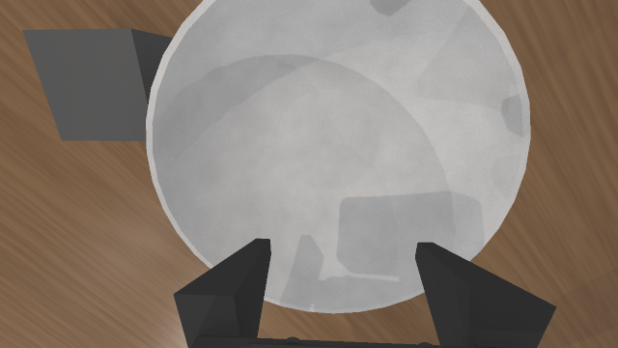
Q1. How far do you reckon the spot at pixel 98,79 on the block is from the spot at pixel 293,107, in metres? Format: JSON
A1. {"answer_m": 0.1}

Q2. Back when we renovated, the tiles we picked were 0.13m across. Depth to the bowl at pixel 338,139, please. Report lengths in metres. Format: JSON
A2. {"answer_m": 0.18}

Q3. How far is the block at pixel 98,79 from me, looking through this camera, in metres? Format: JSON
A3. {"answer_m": 0.13}

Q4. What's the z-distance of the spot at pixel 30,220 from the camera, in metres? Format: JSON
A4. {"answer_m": 0.23}

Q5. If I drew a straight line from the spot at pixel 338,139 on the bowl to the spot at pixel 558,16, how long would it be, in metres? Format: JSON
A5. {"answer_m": 0.15}

